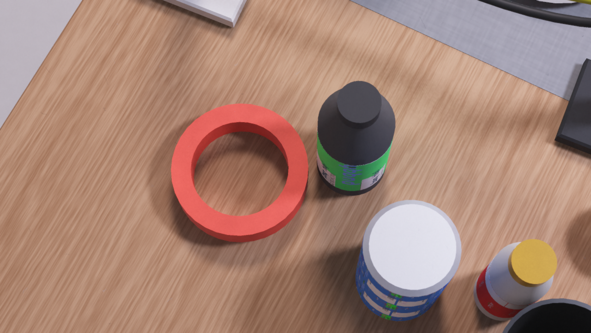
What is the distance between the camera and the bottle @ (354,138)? 732 millimeters.
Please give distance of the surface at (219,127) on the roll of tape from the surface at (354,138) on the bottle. 146 millimeters.
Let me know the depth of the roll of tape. 837 millimeters.
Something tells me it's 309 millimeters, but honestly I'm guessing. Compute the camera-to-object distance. 837 millimeters.
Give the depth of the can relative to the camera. 704 millimeters.
